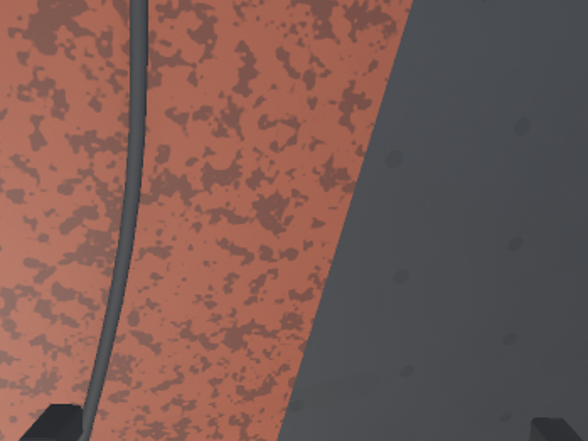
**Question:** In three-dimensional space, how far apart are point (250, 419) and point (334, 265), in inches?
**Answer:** 2 inches

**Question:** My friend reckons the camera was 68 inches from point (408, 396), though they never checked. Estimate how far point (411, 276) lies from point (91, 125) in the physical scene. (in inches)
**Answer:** 4 inches

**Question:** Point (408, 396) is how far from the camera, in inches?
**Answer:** 7 inches

